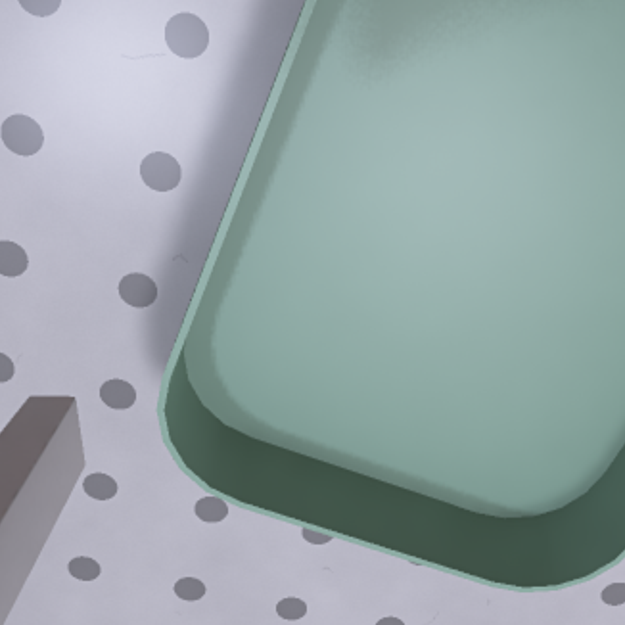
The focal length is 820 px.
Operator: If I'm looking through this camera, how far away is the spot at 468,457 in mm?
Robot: 287 mm.
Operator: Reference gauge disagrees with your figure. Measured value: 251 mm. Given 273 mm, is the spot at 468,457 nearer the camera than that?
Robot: Yep.
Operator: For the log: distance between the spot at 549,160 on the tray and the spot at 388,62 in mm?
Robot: 49 mm.
